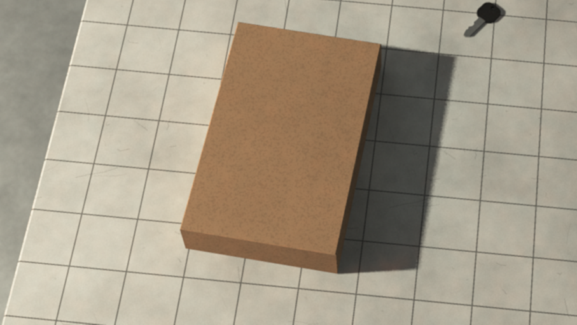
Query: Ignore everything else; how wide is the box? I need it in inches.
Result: Around 5.5 inches
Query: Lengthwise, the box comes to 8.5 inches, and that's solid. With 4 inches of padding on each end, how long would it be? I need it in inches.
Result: 16.5 inches
